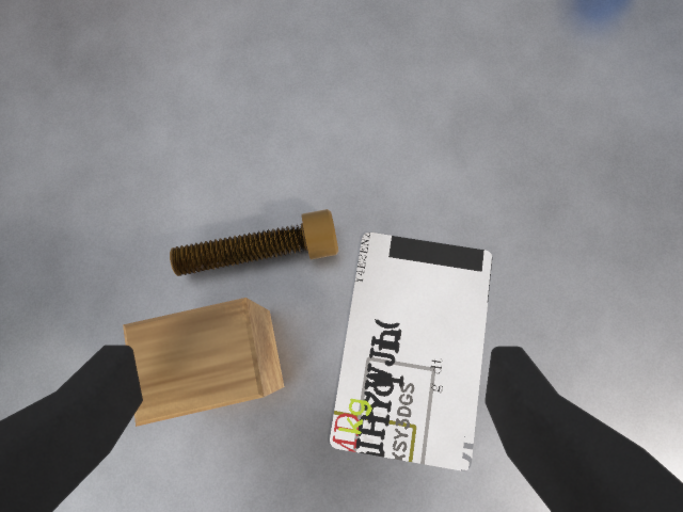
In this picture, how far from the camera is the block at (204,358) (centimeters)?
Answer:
The block at (204,358) has a depth from the camera of 14 centimeters.
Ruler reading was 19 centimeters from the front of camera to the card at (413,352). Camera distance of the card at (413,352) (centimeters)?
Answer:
The camera sees the card at (413,352) at a depth of 19 centimeters.
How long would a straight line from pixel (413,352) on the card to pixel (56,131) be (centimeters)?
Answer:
Pixel (413,352) on the card and pixel (56,131) are 18 centimeters apart.
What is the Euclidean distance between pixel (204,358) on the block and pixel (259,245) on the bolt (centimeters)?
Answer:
The direct distance between pixel (204,358) on the block and pixel (259,245) on the bolt works out to 6 centimeters.
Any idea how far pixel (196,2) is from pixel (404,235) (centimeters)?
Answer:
The vector from pixel (196,2) to pixel (404,235) has a length of 15 centimeters.
